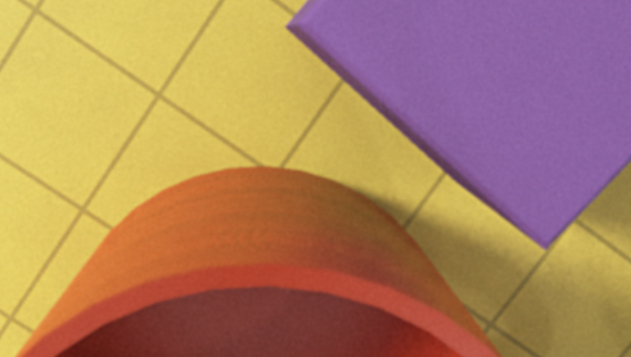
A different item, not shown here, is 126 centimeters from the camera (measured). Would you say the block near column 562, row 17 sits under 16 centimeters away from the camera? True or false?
True

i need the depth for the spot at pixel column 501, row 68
Its depth is about 13 centimeters.

